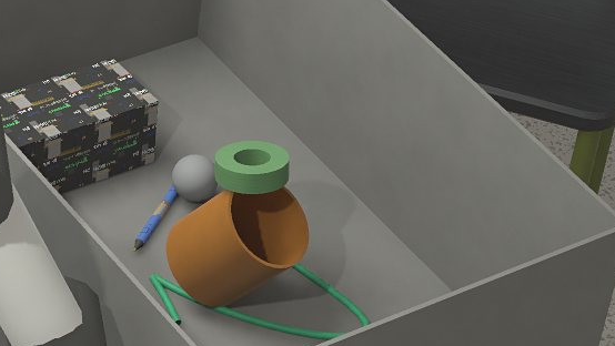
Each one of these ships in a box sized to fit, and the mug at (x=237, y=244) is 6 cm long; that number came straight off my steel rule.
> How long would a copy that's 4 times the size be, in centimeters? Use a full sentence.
That would be 24 cm.
